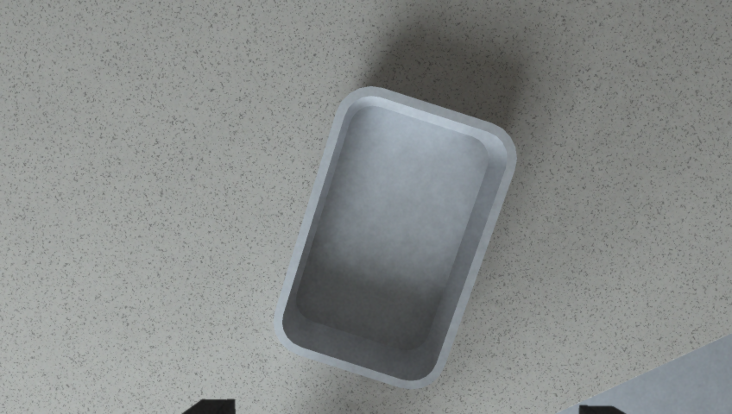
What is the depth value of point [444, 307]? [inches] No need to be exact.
13 in
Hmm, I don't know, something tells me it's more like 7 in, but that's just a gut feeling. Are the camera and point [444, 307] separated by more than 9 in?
Yes
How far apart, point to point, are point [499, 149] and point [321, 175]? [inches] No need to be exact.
5 in
